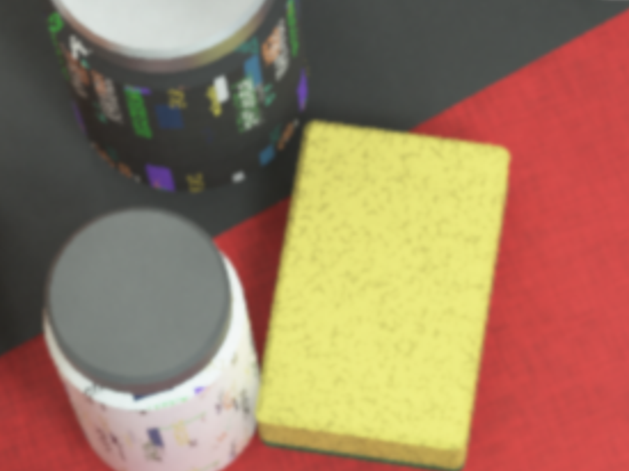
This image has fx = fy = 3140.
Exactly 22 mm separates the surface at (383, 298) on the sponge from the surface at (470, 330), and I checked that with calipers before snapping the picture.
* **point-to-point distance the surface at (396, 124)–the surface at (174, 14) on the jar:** 98 mm
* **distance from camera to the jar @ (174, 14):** 702 mm
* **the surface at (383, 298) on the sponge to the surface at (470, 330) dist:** 22 mm
